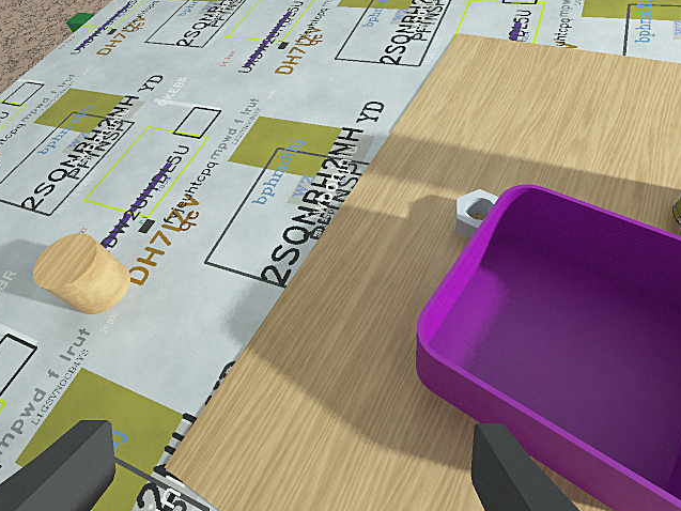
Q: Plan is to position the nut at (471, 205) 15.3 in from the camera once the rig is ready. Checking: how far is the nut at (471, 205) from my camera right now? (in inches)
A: 14.2 in
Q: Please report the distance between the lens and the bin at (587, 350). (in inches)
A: 11.3 in
